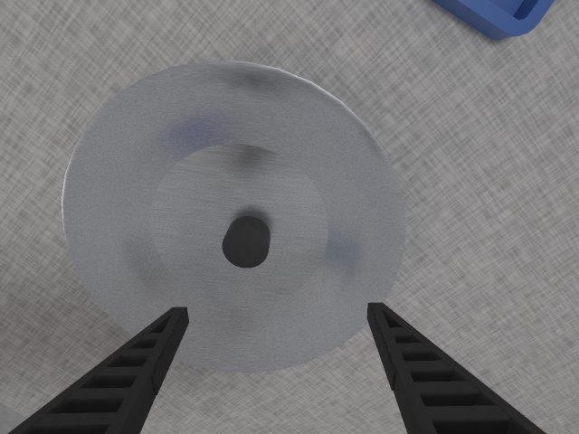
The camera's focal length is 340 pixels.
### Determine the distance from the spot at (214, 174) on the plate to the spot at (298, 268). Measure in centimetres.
8.4

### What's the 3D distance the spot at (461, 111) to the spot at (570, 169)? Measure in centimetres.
8

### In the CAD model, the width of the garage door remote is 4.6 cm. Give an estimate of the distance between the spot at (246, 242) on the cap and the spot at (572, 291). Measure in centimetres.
23.2

